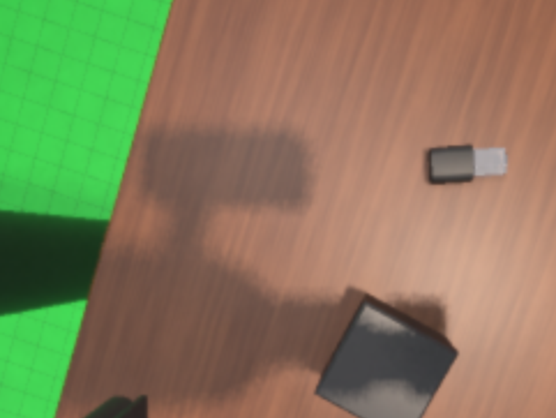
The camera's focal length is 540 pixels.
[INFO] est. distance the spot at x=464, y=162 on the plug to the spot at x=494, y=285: 6 cm
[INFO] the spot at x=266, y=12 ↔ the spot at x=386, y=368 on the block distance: 17 cm
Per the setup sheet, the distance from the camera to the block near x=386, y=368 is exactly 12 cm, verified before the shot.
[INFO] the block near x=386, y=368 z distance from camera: 12 cm
